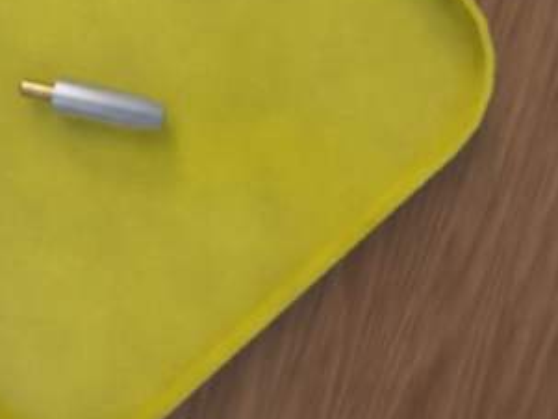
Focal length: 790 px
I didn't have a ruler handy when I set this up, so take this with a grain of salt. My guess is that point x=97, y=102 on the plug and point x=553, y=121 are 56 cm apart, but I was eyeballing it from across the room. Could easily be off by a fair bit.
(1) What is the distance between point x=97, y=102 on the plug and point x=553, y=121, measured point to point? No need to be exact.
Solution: ~14 cm
